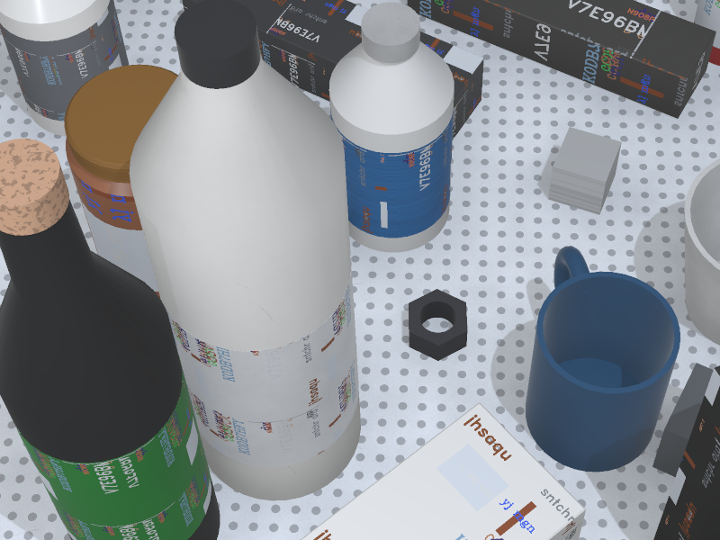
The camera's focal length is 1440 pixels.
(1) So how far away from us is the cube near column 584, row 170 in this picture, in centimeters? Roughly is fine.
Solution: The range from the camera to the cube near column 584, row 170 is 83cm.
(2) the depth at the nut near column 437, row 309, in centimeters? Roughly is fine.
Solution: The z-distance from the camera to the nut near column 437, row 309 is 81cm.
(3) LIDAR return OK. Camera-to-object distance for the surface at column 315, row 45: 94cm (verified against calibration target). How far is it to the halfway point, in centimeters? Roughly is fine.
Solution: Going by the figure you gave, it's 47cm.
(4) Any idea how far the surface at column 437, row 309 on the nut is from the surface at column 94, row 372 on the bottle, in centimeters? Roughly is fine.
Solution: As the crow flies, the surface at column 437, row 309 on the nut to the surface at column 94, row 372 on the bottle is 31cm.
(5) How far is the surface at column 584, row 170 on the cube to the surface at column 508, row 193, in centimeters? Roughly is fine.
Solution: The vector from the surface at column 584, row 170 on the cube to the surface at column 508, row 193 has a length of 6cm.
